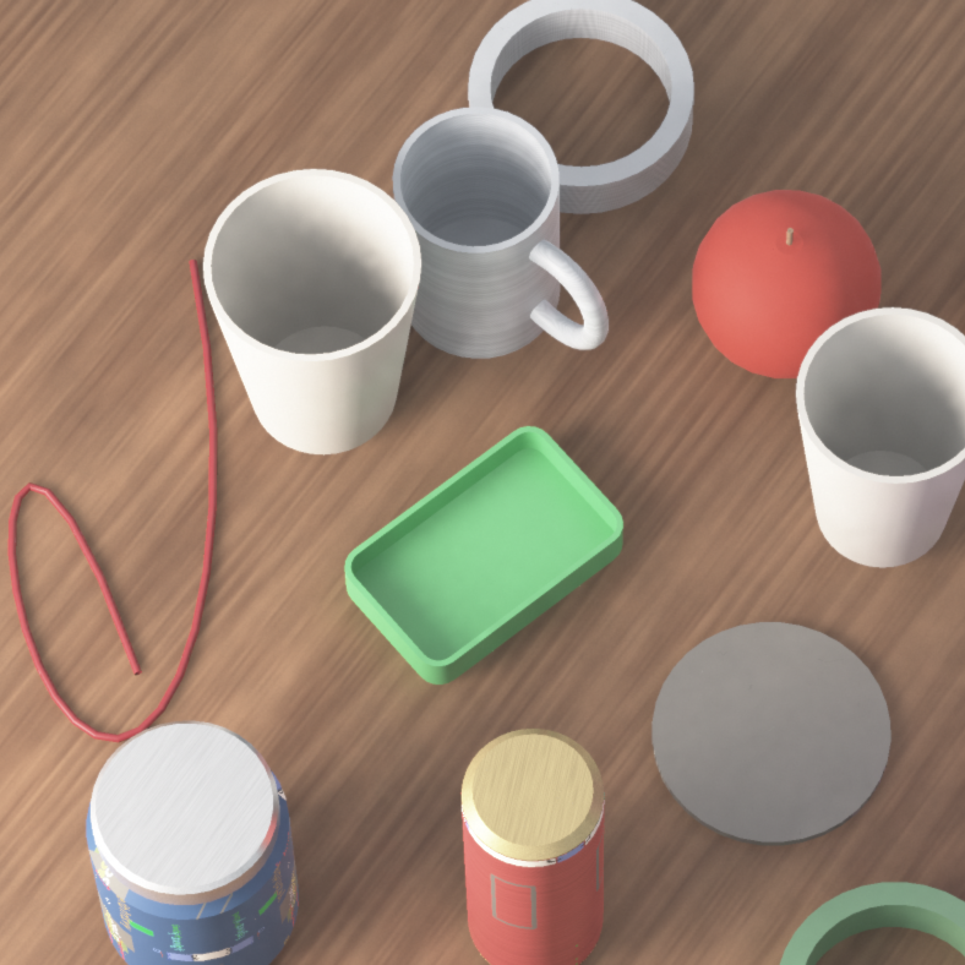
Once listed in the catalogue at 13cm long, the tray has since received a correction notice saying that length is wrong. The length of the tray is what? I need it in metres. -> 0.11 m
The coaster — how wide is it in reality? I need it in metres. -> 0.09 m
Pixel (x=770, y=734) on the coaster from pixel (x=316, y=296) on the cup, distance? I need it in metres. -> 0.26 m
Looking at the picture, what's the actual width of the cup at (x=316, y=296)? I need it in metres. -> 0.08 m
